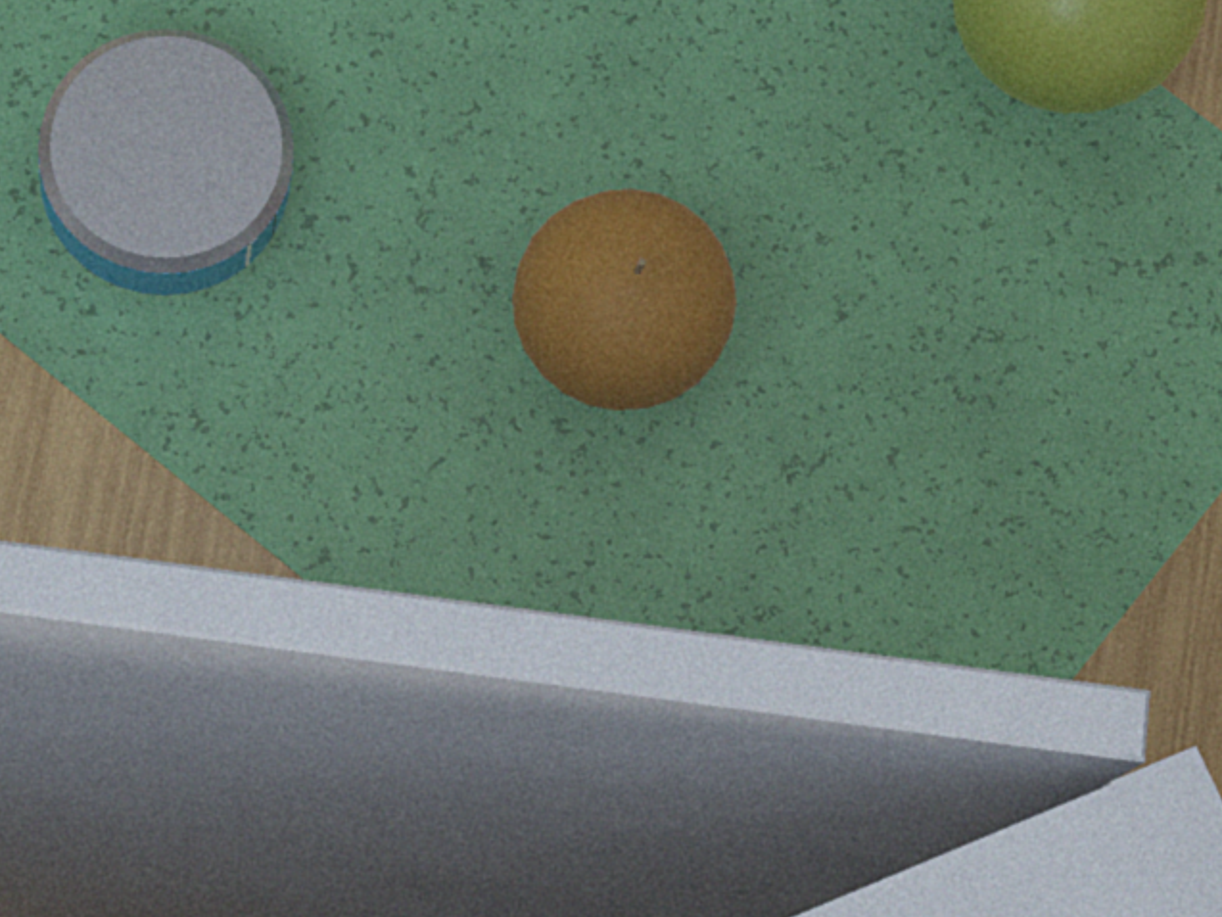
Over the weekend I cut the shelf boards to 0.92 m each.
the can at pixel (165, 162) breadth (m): 0.08
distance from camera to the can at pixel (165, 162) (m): 1.25
